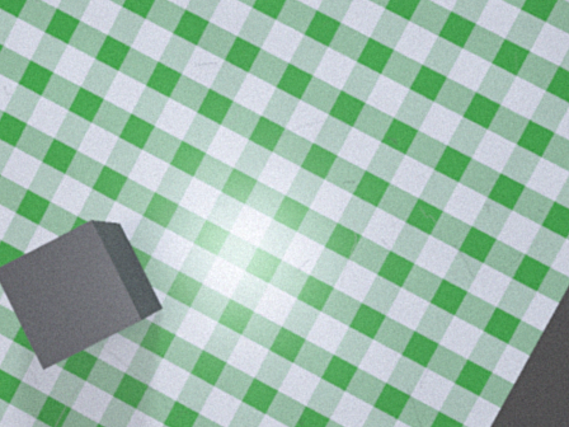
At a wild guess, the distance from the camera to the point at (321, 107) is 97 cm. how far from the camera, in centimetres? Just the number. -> 27
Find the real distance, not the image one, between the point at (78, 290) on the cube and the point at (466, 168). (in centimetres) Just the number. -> 17
